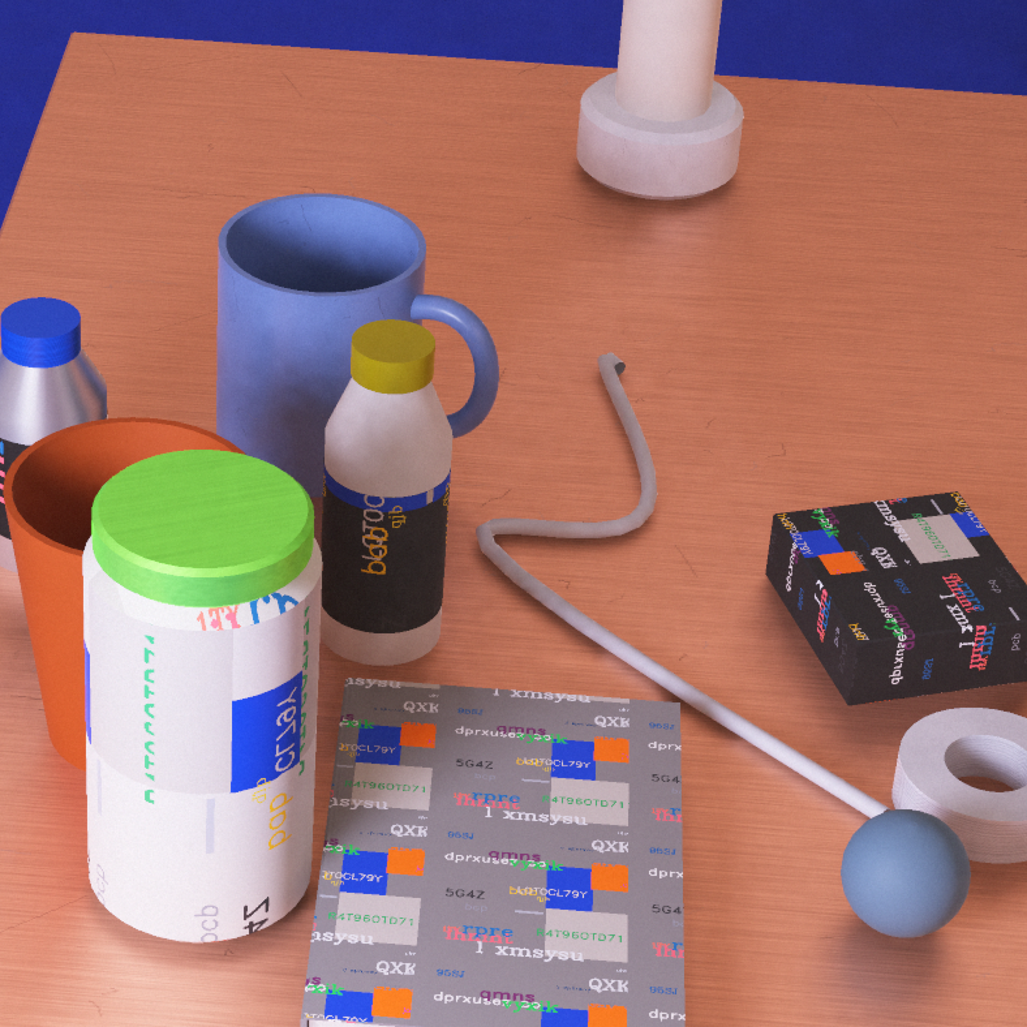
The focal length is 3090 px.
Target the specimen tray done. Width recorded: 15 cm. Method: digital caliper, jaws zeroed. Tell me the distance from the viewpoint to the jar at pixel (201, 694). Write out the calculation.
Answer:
Real span ~ 7.4 cm
Opposite edges: (85, 695), (317, 695)
Span in pixels = 317 - 85 = 232 px
Depth = focal length * real span / span in pixels = 3090 * 7.4 / 232 = 98.6 cm
